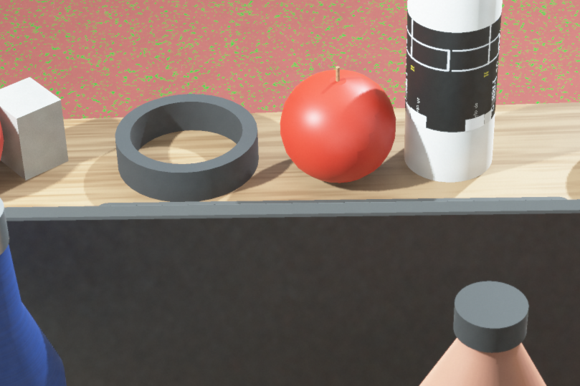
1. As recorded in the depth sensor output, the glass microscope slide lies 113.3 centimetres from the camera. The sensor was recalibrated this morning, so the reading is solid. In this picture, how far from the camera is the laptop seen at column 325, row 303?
76.9 centimetres
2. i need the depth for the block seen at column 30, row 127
105.8 centimetres
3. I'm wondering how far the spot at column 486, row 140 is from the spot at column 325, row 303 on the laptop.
32.2 centimetres
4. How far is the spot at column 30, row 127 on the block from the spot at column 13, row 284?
39.4 centimetres
